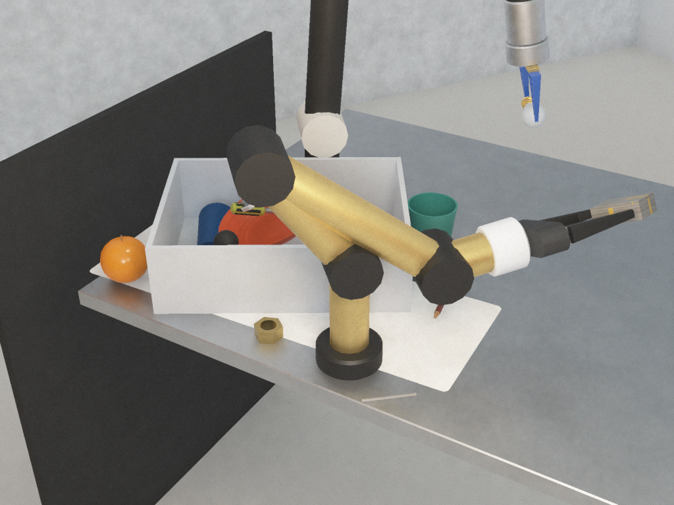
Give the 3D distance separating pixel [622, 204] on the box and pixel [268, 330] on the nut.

53.5 centimetres

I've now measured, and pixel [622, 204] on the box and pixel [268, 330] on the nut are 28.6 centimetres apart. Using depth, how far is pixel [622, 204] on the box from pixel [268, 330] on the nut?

28.6 centimetres

